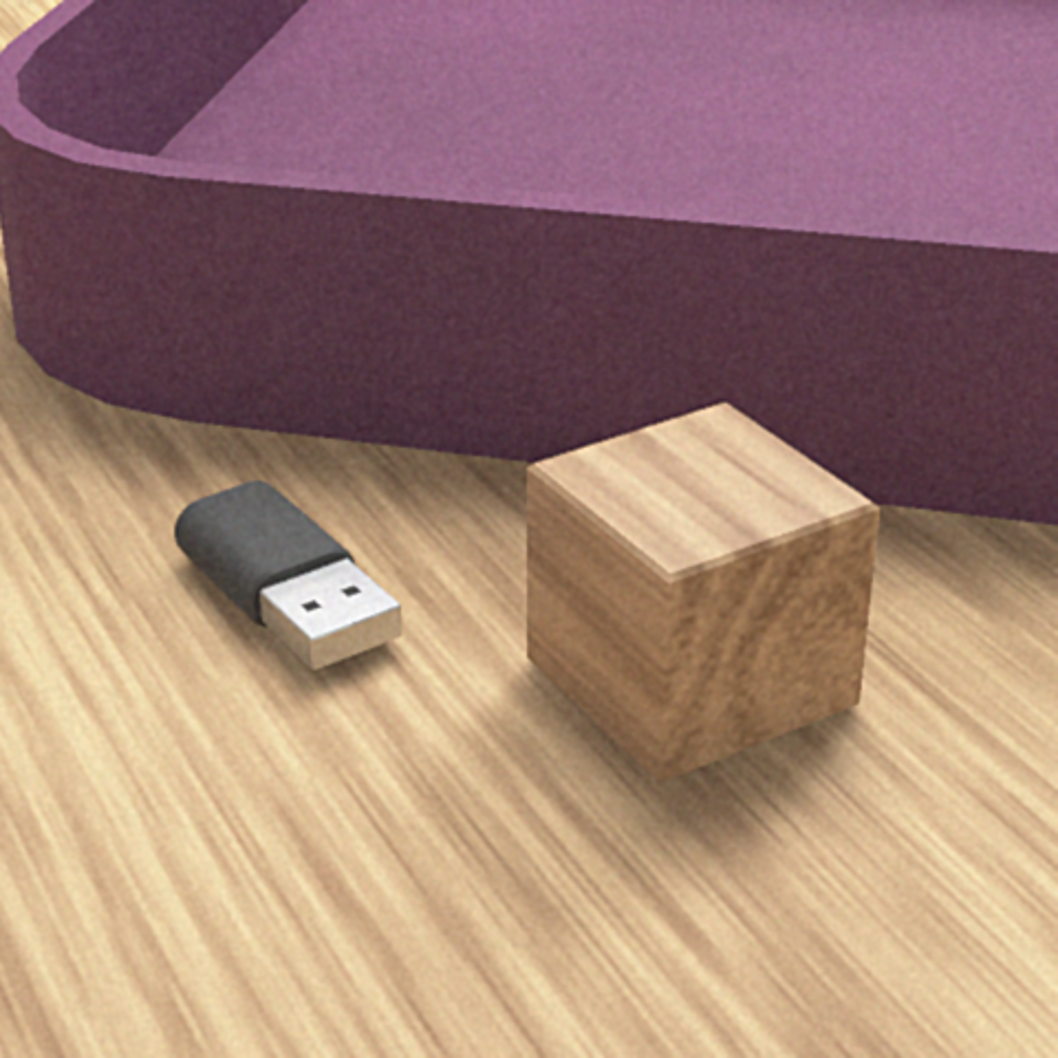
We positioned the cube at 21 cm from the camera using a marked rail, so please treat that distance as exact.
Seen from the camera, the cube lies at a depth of 21 cm.
